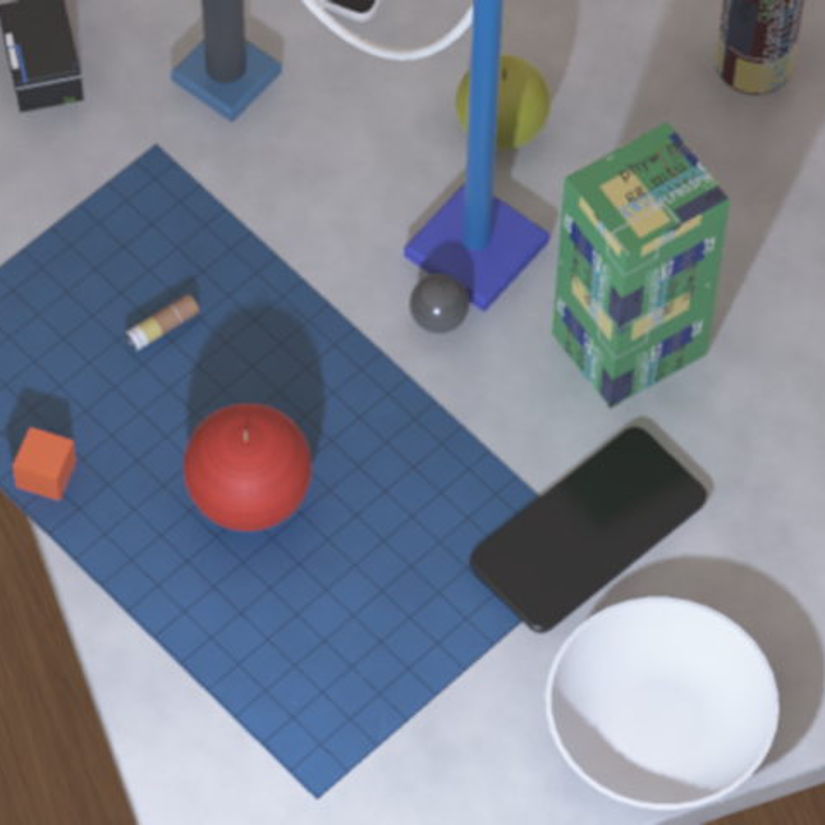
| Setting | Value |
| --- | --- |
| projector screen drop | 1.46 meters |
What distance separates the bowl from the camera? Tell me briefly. 2.55 meters or so.
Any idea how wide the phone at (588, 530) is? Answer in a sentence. That'd be about 0.07 meters.
